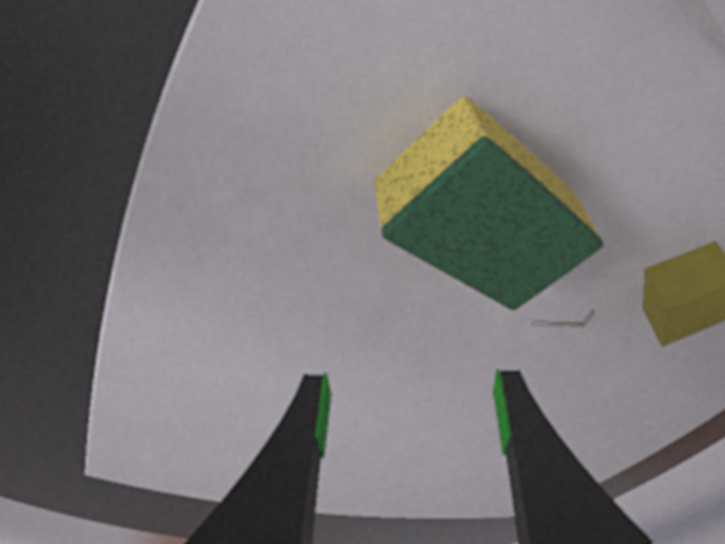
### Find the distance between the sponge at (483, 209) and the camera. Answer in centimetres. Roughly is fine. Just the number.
20

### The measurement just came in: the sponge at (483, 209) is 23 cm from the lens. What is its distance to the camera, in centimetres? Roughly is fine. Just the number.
23

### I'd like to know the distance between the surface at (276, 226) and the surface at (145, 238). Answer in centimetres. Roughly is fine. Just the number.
8

